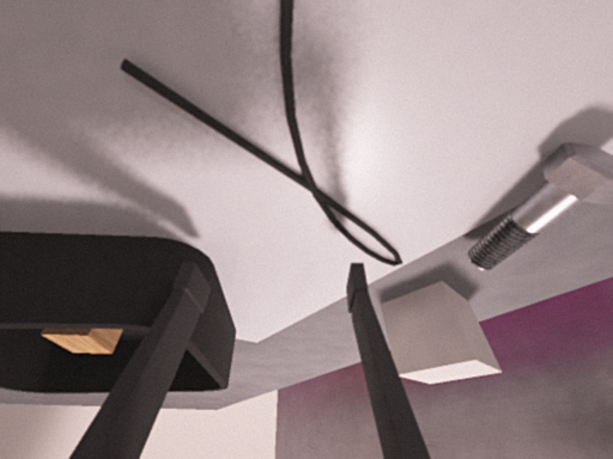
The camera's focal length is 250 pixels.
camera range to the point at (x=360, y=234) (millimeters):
152
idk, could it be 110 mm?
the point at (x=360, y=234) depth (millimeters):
152
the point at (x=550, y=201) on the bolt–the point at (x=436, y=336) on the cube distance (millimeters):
118
